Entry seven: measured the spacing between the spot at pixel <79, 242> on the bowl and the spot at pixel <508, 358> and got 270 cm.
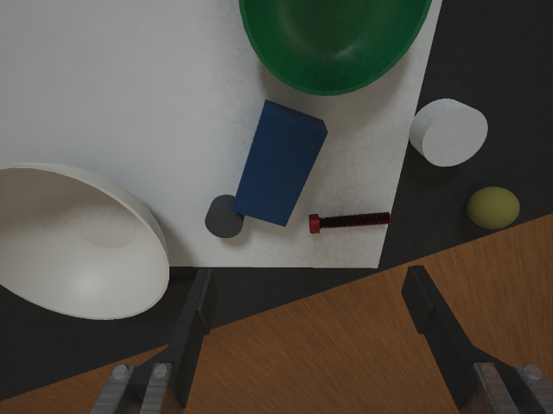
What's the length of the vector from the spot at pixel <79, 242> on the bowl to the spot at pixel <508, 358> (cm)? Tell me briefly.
According to the information above, 270cm.
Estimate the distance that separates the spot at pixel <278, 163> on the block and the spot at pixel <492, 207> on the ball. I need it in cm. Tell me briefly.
Straight line: 18cm.
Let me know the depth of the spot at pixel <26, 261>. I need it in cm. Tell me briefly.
Depth: 27.8cm.
